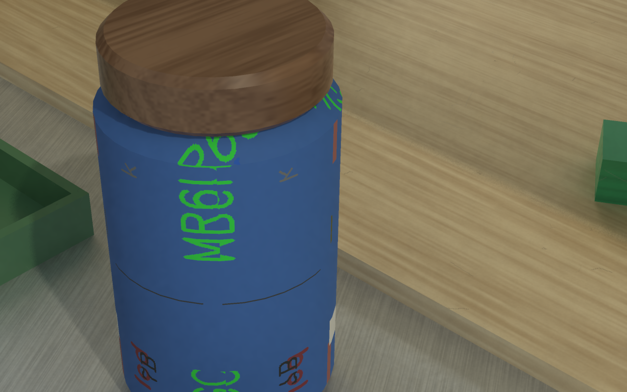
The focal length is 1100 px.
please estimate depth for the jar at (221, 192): 250 millimetres
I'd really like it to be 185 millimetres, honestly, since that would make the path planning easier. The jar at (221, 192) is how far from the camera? 250 millimetres
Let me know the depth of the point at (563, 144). 414 millimetres
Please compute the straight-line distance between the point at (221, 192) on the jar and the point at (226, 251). 17 millimetres
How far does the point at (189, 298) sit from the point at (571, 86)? 238 millimetres
